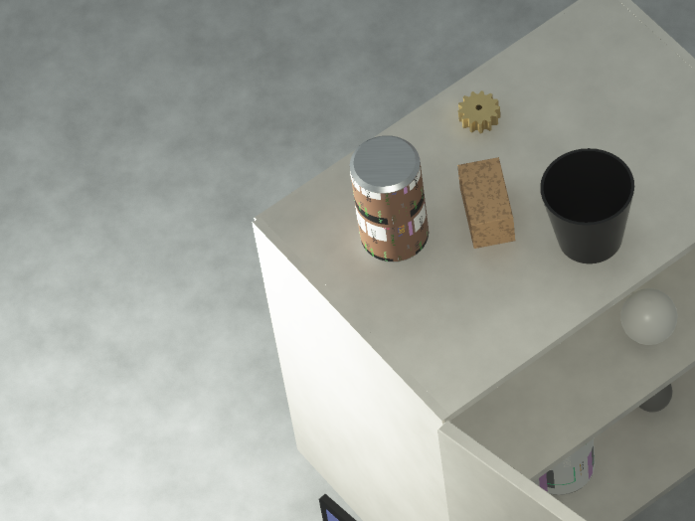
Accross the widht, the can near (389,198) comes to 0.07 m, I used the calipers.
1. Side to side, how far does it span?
0.07 m.
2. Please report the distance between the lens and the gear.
3.62 m.
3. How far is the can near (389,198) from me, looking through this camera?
3.45 m.
